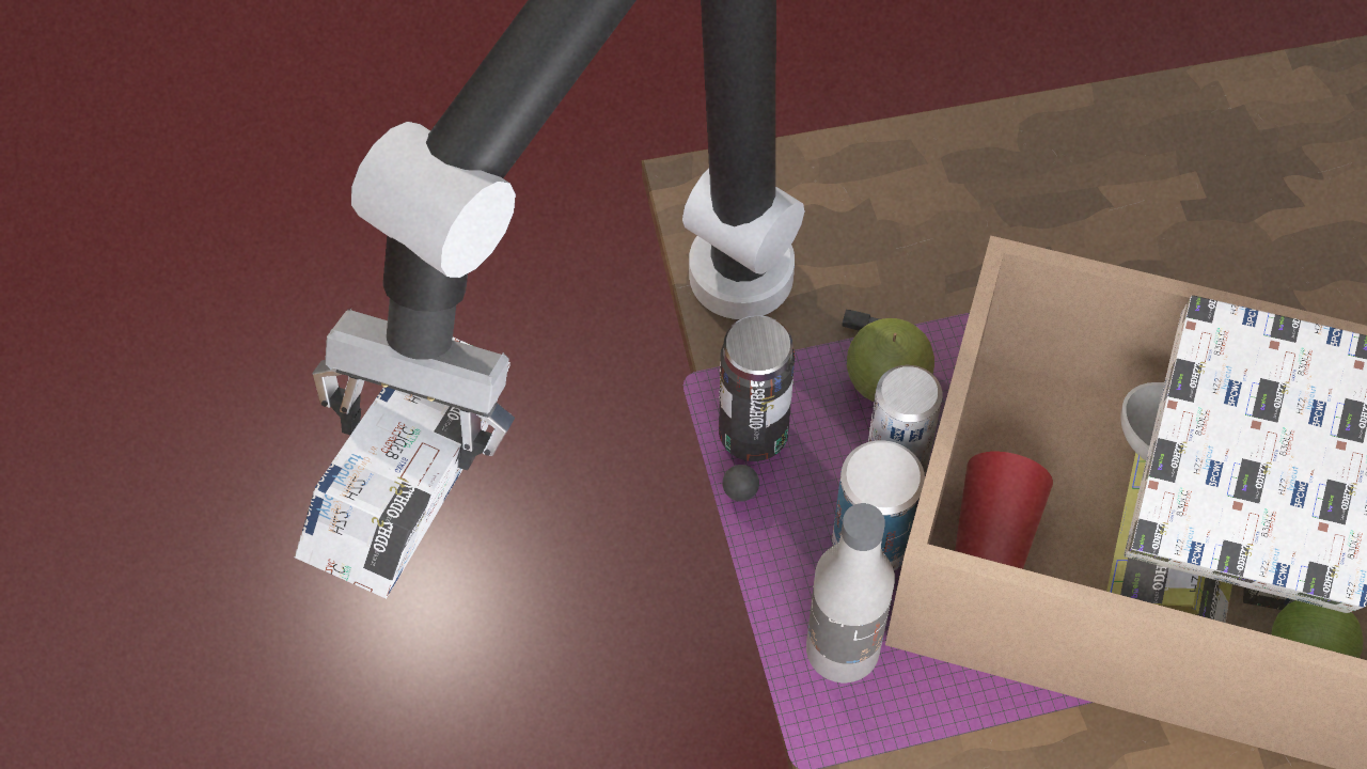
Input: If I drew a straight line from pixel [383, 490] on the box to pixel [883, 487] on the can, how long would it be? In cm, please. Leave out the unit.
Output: 42
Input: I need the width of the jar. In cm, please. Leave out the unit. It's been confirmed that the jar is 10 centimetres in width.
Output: 10
